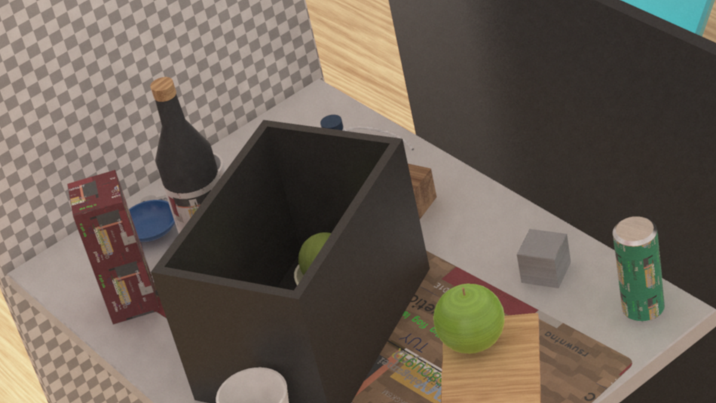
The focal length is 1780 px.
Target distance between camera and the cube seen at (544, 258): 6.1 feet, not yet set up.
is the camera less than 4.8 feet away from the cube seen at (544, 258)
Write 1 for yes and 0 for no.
0
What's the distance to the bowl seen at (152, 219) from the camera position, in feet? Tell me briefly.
Depth: 8.4 feet.
